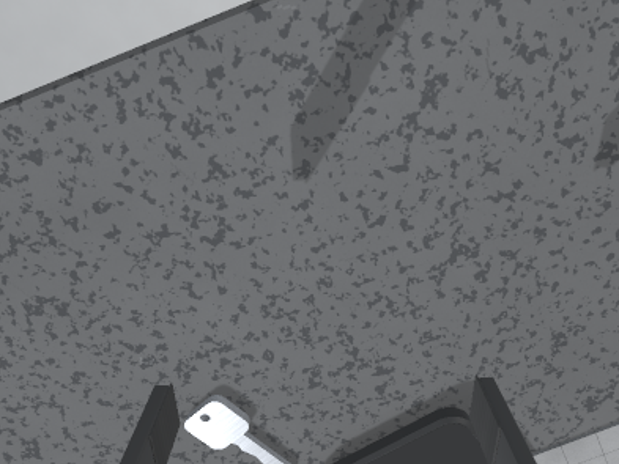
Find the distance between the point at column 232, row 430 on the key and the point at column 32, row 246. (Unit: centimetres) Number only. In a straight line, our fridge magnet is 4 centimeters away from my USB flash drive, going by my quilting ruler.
9.9
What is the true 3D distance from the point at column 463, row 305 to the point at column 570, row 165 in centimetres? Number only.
5.8
